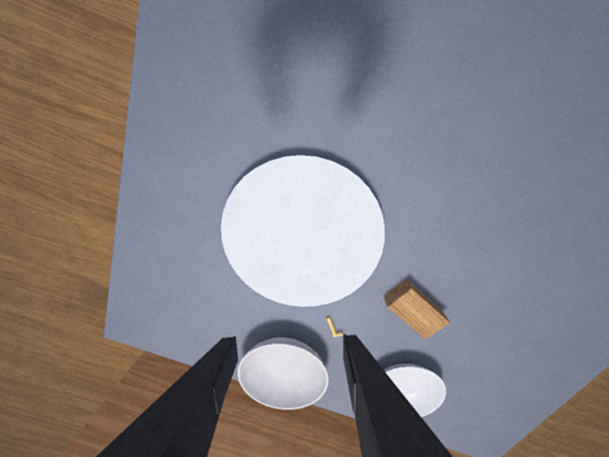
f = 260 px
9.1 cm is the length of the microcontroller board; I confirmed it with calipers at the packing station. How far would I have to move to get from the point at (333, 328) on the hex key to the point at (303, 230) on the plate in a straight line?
20.1 cm.
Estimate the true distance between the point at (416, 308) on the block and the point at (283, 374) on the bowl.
30.3 cm.
